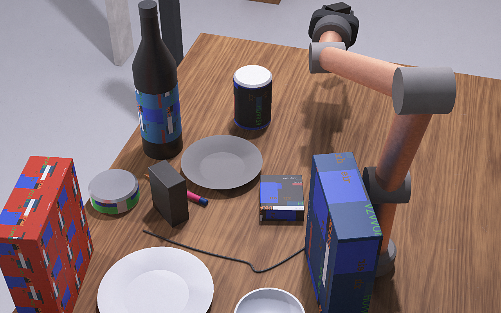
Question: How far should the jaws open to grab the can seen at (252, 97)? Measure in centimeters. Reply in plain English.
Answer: The width across the can seen at (252, 97) works out to 7 cm.

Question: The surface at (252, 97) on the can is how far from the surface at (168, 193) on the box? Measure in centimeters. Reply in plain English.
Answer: The distance from the surface at (168, 193) on the box to the surface at (252, 97) on the can is 29 cm.

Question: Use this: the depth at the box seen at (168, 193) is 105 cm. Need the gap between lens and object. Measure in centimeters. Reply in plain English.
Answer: The range from the camera to the box seen at (168, 193) is 105 cm.

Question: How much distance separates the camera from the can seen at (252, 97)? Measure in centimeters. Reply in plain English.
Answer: The camera is separated from the can seen at (252, 97) by 124 cm.

